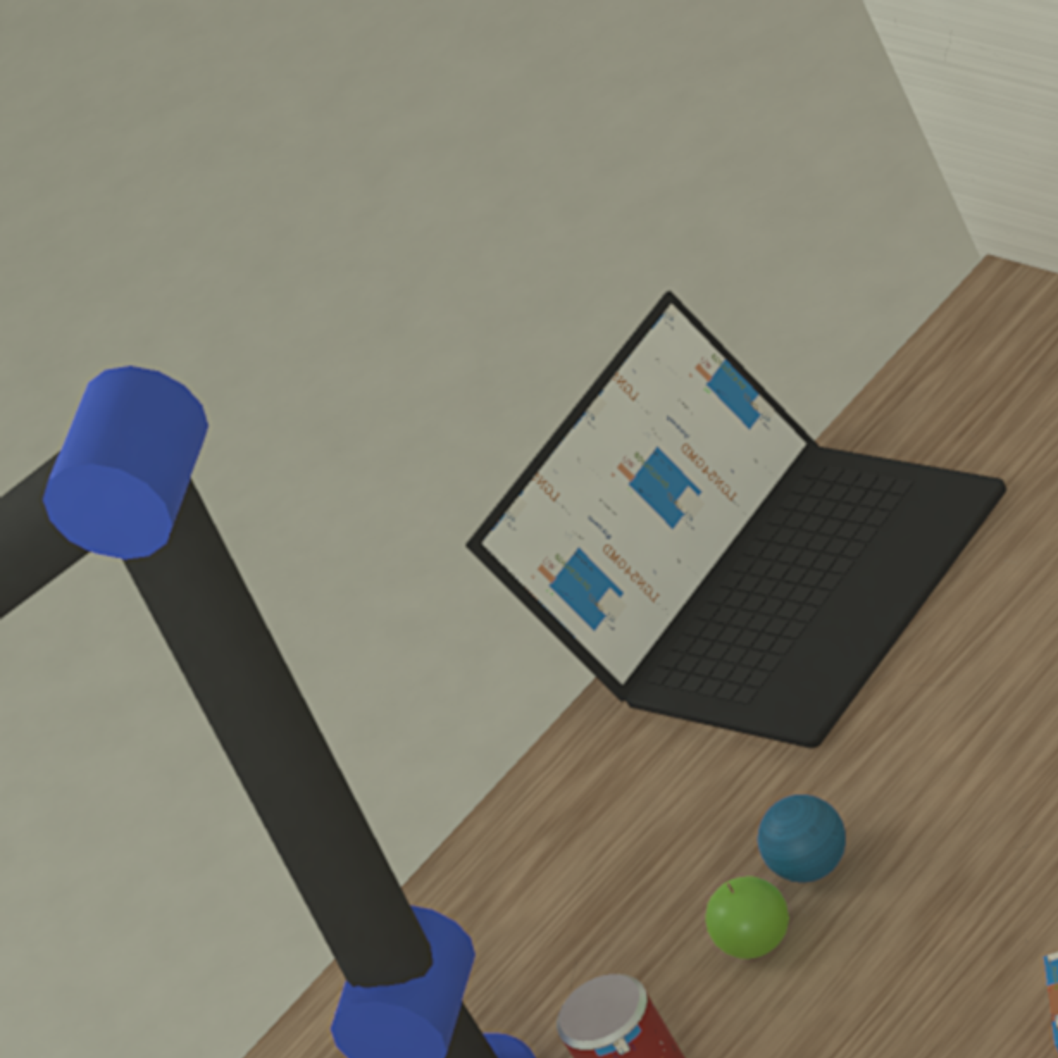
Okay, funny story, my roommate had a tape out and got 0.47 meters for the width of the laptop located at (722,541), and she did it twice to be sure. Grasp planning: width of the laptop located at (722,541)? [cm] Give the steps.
Real size ≈ 47.0 cm (as stated)
No estimate is needed, so the answer is 47.0 cm.
